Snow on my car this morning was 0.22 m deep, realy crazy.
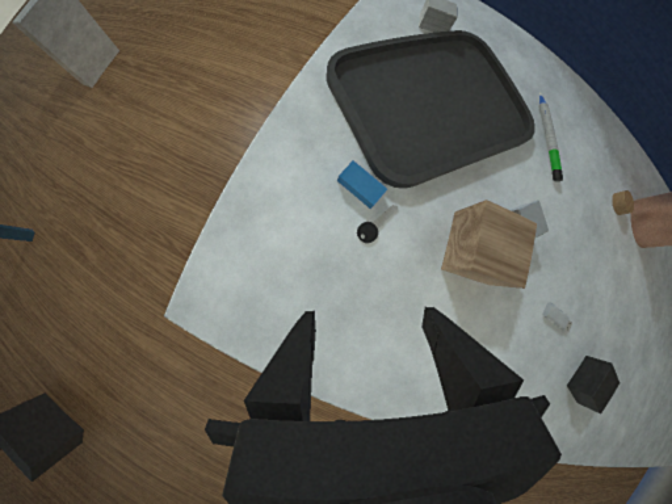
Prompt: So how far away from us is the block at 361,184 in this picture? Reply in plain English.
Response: It's roughly 0.246 m from the lens.

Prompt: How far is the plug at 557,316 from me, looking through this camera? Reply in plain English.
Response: I'd say 0.265 m.

